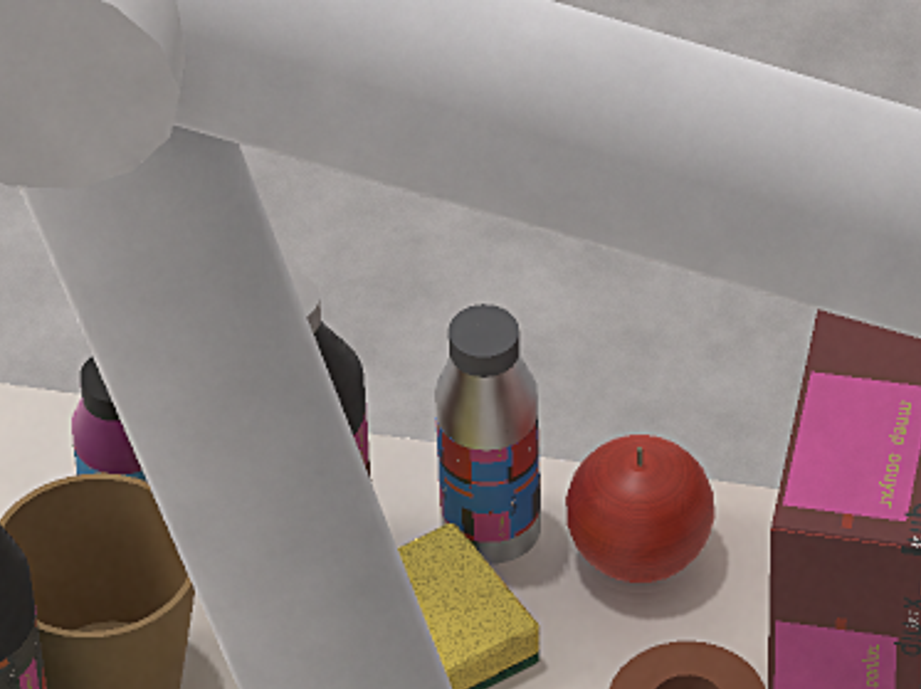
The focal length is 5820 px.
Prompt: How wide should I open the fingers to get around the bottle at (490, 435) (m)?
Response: 0.04 metres

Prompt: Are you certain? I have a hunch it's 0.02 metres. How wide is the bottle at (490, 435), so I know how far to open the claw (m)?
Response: 0.04 metres

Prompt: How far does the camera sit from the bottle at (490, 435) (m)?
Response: 2.49 metres

